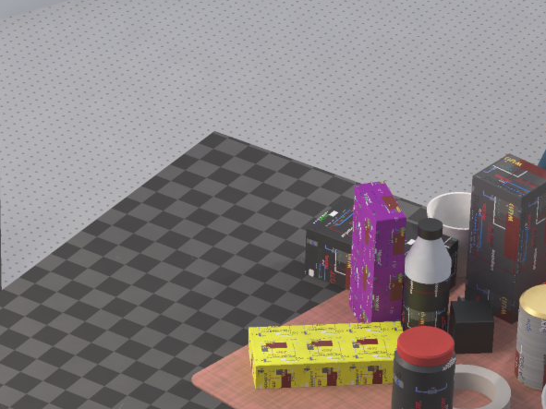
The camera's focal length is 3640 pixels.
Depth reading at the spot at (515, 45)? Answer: Its depth is about 6.8 m.
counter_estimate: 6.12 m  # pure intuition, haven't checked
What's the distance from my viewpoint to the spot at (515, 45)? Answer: Estimated at 6.8 m.
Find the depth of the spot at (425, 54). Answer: About 6.76 m from the camera.
